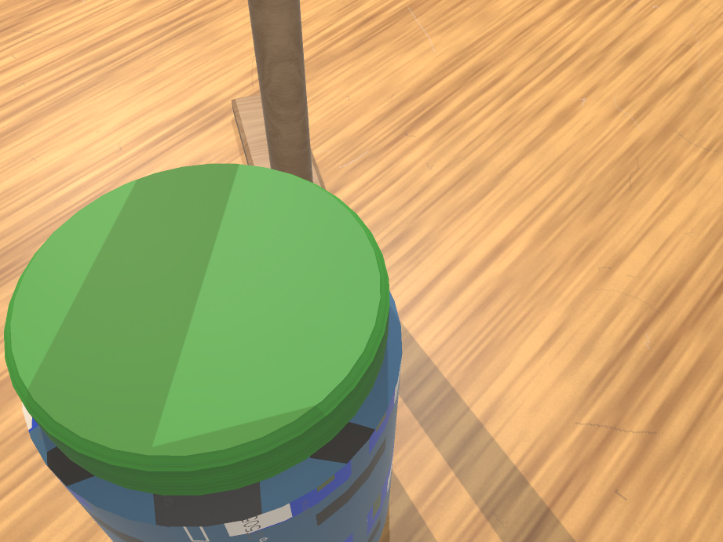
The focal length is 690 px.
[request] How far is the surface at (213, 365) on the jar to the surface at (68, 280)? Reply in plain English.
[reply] The surface at (213, 365) on the jar and the surface at (68, 280) are 3.9 cm apart.
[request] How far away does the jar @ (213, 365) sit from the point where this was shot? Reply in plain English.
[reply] The jar @ (213, 365) is at a depth of 12.9 cm.
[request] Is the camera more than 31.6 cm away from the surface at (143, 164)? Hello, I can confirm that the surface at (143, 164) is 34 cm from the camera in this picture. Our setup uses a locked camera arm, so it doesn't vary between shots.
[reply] yes
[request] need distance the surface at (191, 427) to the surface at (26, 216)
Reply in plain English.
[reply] The surface at (191, 427) and the surface at (26, 216) are 23.7 cm apart.
